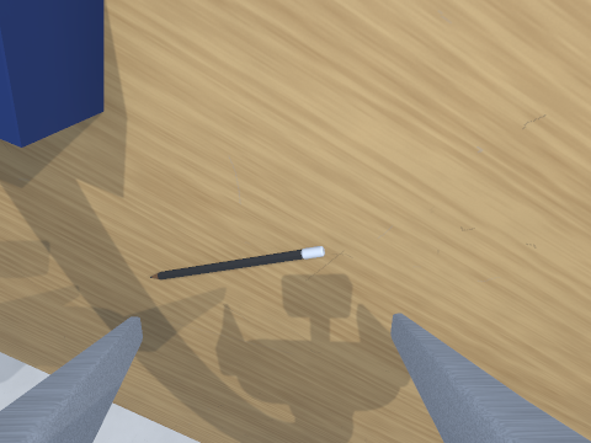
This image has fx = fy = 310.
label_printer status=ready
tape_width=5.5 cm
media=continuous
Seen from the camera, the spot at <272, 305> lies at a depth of 24.9 cm.
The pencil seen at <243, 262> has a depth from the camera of 21.9 cm.
